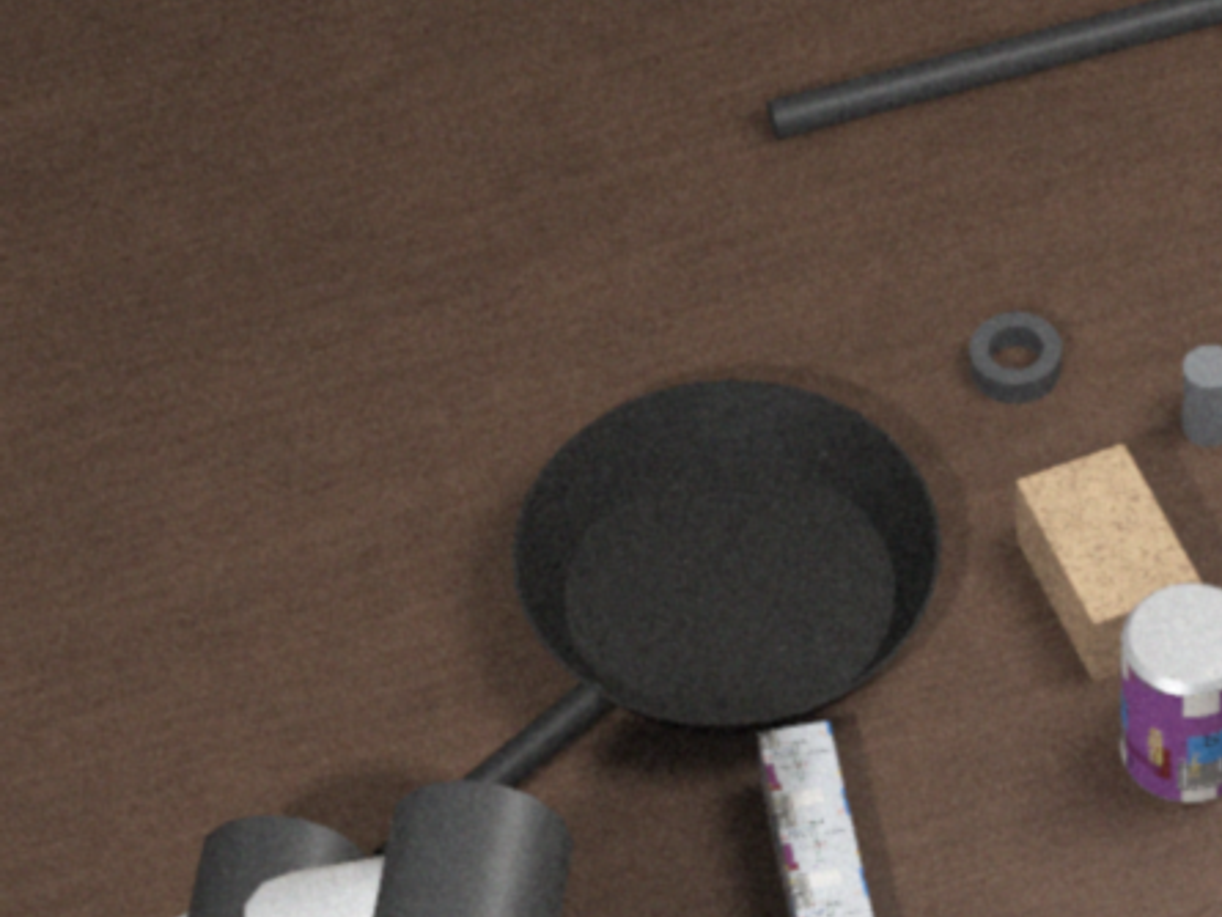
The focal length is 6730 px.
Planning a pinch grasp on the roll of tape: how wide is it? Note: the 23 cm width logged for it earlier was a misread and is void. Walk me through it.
Depth ≈ 385.4 cm
Edge pixels: (970, 358), (1061, 358)
Size in the image = 1061 - 970 = 91 px
Actual size = depth · size in the image / focal length = 385.4 · 91 / 6730 = 5.2 cm
